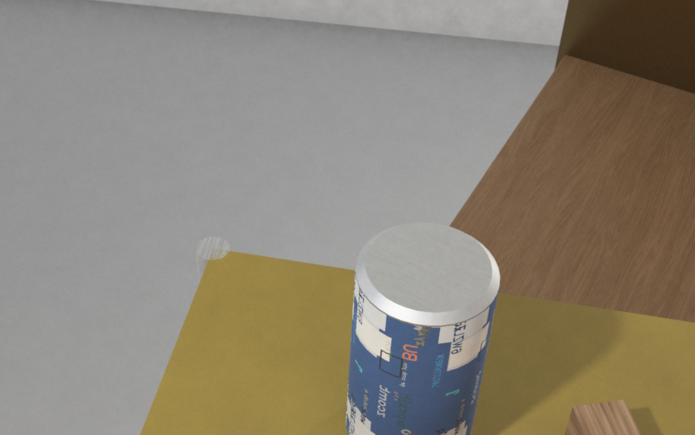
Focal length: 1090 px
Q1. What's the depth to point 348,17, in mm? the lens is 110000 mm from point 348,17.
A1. Roughly 3272 mm. The 110000 mm figure must have the wrong number or unit.

